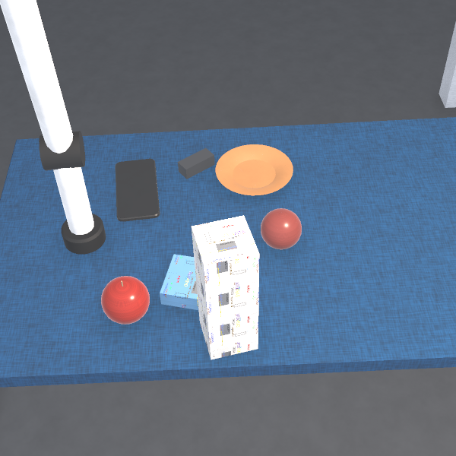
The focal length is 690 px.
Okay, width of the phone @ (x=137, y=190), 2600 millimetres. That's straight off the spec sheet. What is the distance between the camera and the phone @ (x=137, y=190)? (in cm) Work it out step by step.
2600 millimetres can't be right, so I'll go by the picture.
True span ≈ 7.2 cm
Opposite edges: (117, 191), (157, 188)
Span in the image = sqrt((157 - 117)^2 + (191 - 188)^2) = 40 px
Distance = focal length * true span / span in the image = 690 * 7.2 / 40 = 124.2 cm
